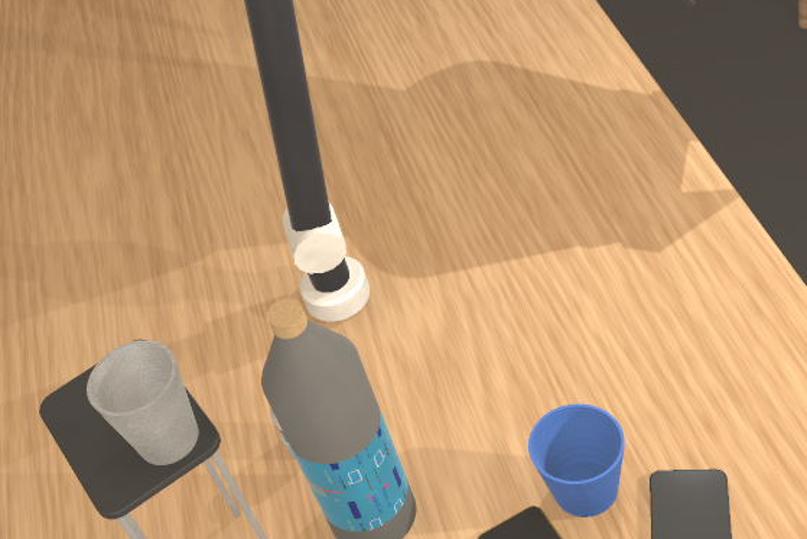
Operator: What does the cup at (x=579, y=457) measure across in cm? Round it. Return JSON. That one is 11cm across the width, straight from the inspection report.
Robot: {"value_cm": 11}
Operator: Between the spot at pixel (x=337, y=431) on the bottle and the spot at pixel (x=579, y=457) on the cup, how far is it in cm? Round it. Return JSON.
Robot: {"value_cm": 36}
